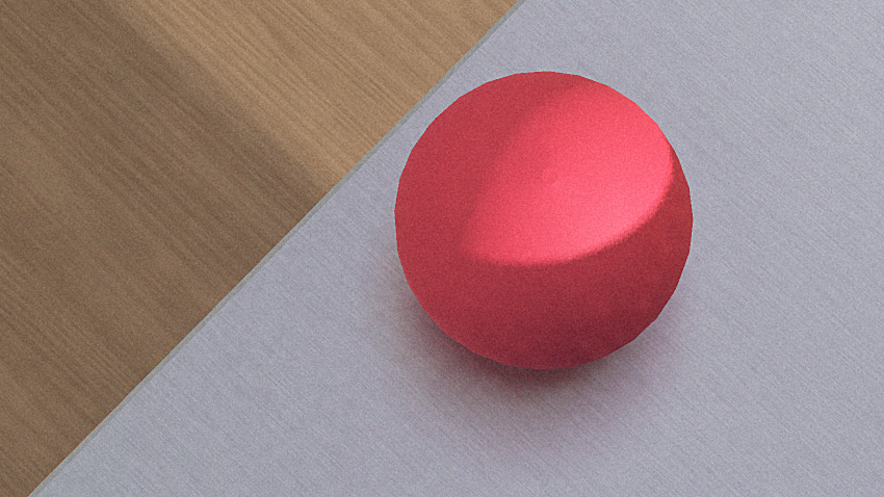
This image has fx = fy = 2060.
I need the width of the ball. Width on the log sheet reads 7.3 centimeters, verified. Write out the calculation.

Actual size ≈ 7.3 cm (your figure)
No estimate is needed, so the answer is 7.3 cm.
